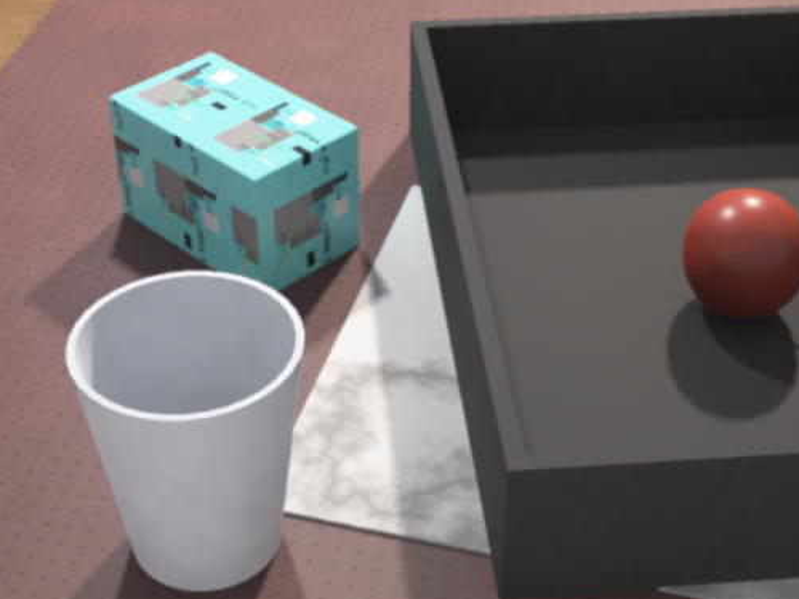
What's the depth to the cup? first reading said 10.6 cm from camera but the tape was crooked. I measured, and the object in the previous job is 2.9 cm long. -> ~54.5 cm
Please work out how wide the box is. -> ~10.2 cm
